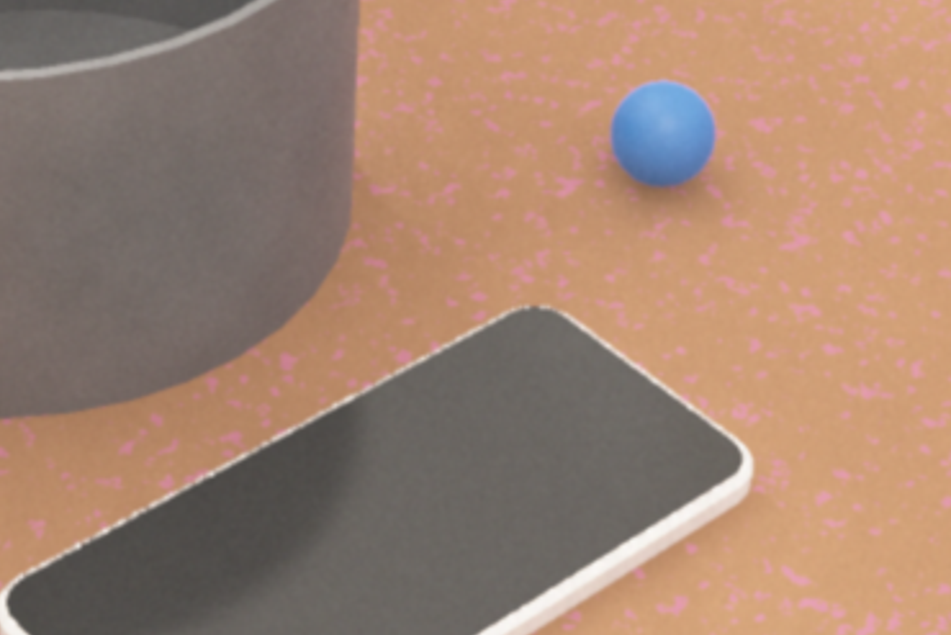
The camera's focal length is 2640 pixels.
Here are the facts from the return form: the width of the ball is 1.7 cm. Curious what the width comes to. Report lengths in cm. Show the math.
Actual span = 1.7 cm (from the question)
Answer: 1.7 cm
